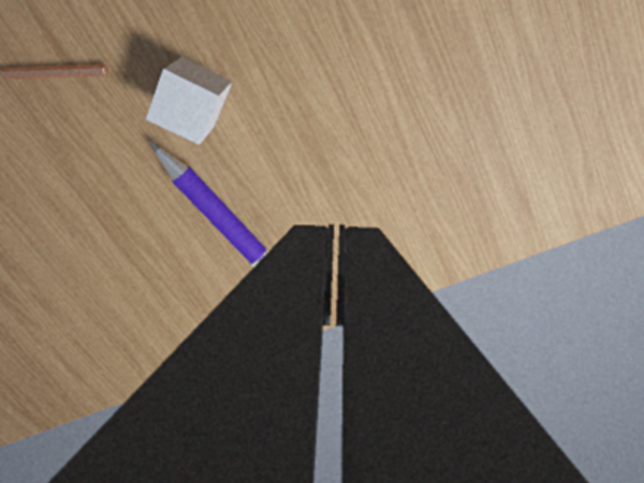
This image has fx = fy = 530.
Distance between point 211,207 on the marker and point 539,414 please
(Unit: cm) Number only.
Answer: 140
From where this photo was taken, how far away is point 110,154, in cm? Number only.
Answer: 39.7
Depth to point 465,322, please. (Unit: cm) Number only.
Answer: 135.2
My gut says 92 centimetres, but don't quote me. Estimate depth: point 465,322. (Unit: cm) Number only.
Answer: 135.2
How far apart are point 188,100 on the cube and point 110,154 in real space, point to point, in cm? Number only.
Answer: 9.8
